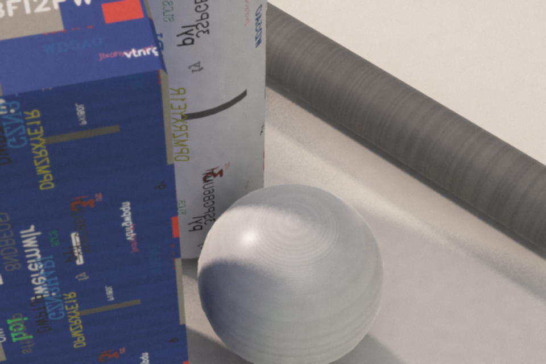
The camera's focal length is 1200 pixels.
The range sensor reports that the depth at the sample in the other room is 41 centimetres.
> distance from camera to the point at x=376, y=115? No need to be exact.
42 centimetres
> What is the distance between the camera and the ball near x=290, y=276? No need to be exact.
33 centimetres
